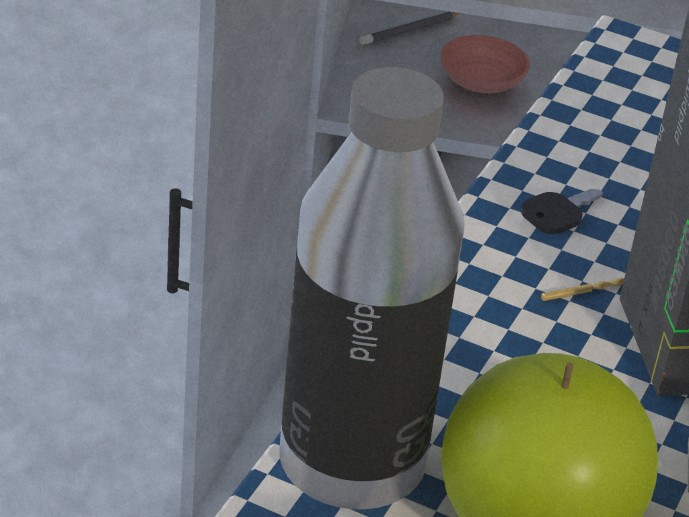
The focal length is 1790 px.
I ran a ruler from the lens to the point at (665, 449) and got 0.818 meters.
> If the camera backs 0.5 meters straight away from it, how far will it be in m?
1.318 meters
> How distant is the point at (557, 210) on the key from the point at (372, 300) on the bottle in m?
0.271 meters
